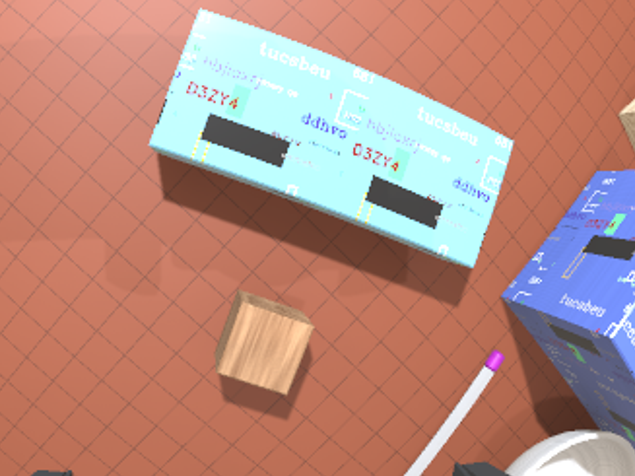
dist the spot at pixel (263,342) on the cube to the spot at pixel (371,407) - 7.2 cm
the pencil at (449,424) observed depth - 23.5 cm
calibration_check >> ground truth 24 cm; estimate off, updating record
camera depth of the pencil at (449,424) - 24 cm
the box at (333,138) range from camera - 19.2 cm
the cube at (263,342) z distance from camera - 19.4 cm
